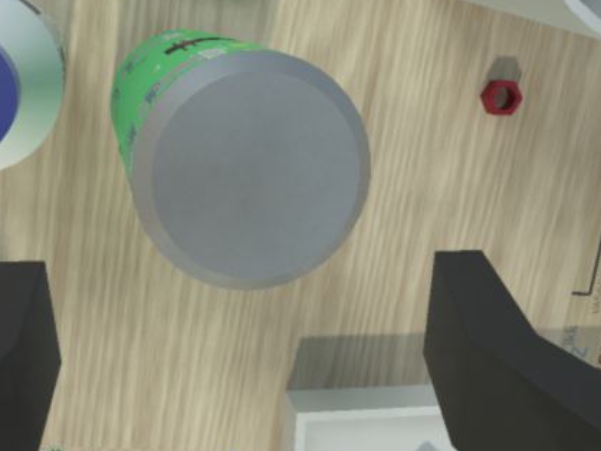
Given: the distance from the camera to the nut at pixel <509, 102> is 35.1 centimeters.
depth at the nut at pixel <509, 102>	35.1 centimeters
